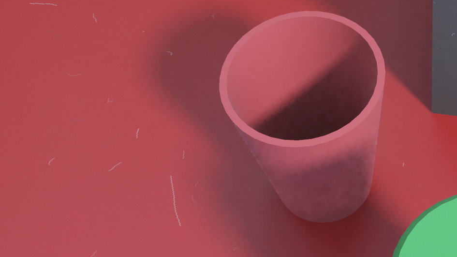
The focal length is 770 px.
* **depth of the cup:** 36.3 cm
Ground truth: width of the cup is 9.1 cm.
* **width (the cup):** 9.1 cm
